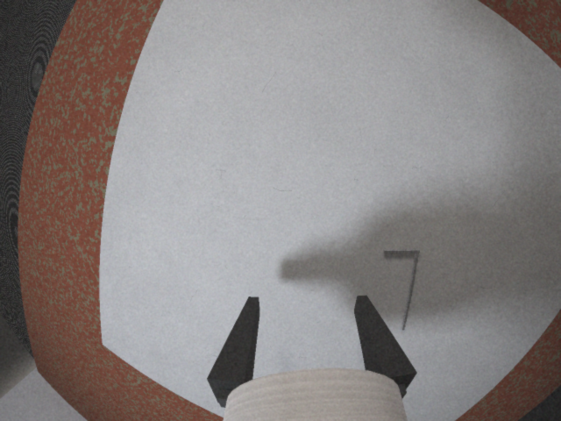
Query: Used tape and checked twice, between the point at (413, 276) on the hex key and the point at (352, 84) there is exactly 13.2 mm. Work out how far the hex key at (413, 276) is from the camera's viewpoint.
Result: Approx. 16.4 centimeters
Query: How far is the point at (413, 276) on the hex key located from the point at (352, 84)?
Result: That 13.2 mm doesn't fit this picture. I'd estimate 13.2 centimeters.
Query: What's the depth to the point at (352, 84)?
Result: Approx. 14.5 centimeters
